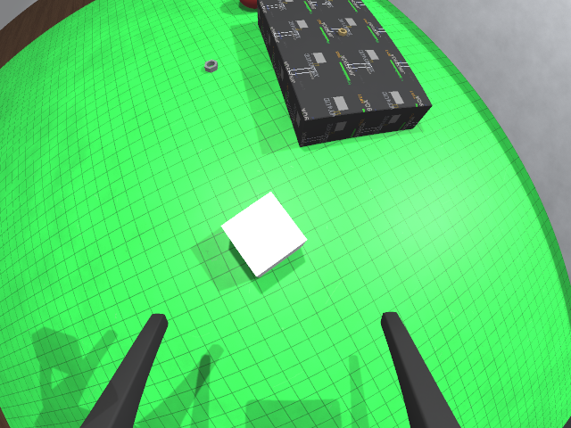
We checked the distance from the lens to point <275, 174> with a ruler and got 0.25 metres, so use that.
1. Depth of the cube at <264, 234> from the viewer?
About 0.19 metres.
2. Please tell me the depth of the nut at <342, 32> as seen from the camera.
About 0.24 metres.
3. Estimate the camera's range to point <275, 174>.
0.25 metres.
